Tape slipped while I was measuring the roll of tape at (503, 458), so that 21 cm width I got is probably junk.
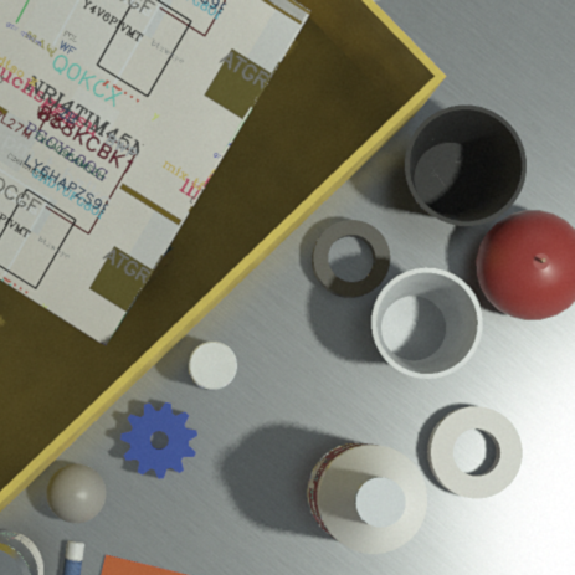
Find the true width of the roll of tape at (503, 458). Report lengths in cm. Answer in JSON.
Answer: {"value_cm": 6}
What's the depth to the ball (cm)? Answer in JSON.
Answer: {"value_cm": 140}
